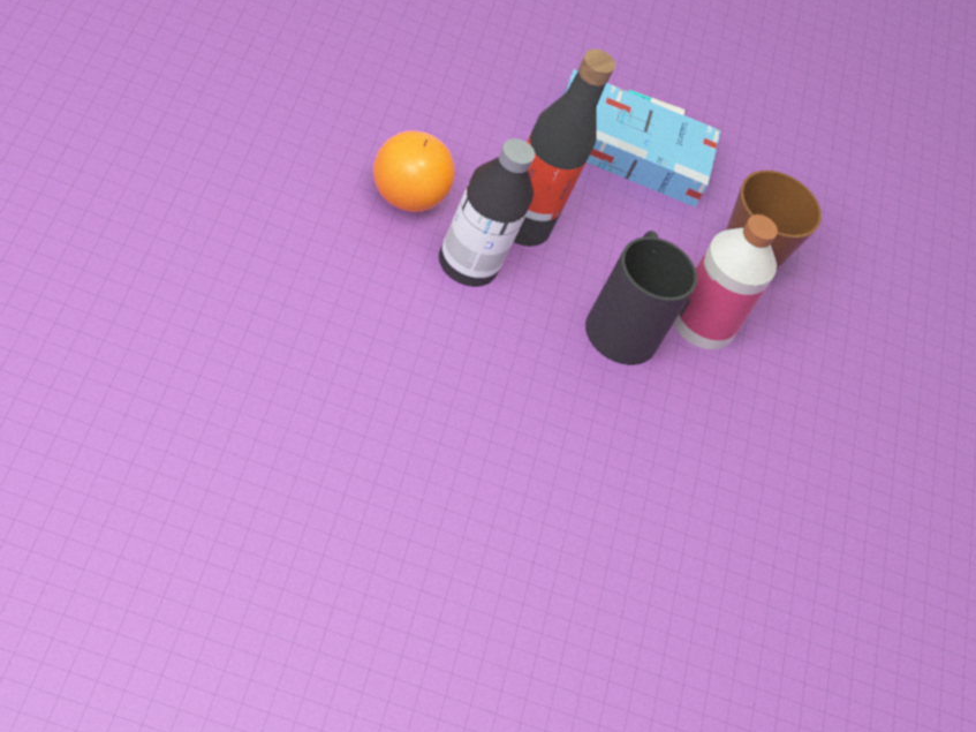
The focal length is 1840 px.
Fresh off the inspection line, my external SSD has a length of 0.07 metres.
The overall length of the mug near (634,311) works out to 0.13 metres.
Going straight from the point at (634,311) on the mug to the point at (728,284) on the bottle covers 0.1 metres.
